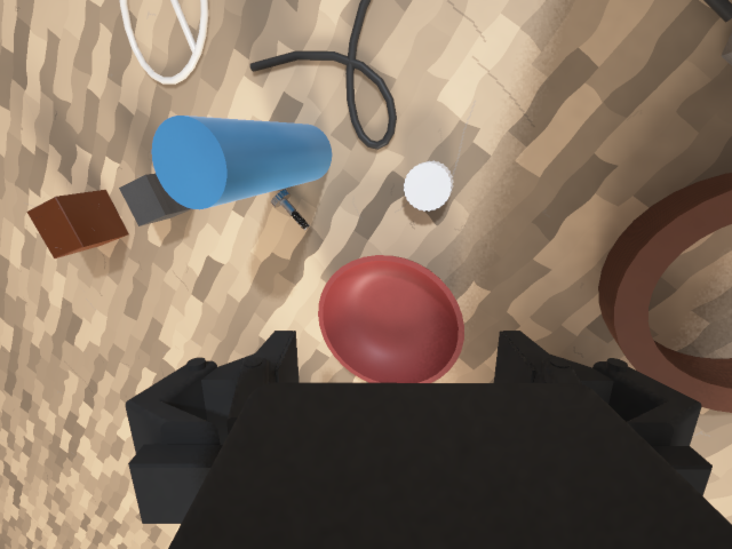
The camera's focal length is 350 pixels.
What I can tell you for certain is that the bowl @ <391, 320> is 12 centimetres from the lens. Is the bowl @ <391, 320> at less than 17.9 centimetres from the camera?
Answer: yes
